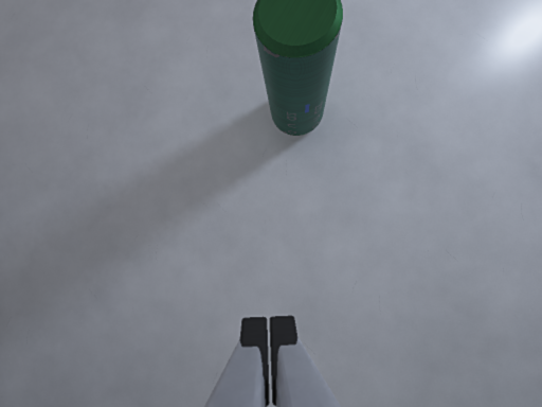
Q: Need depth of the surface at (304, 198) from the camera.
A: About 28.6 cm.
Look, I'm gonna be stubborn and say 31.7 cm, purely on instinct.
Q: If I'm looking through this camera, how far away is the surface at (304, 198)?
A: About 28.6 cm.
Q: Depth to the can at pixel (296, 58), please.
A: About 16.9 cm.
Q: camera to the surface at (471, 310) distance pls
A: About 26 cm.
